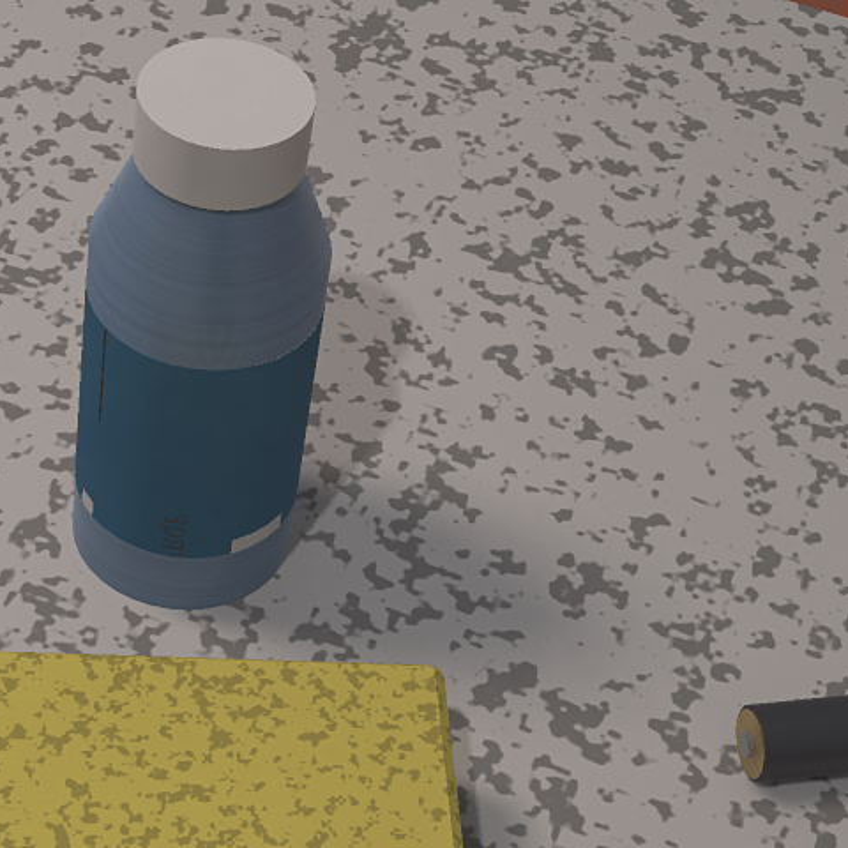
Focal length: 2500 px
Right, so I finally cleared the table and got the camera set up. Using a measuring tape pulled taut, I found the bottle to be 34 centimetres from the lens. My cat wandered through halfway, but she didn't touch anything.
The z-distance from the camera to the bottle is 34 centimetres.
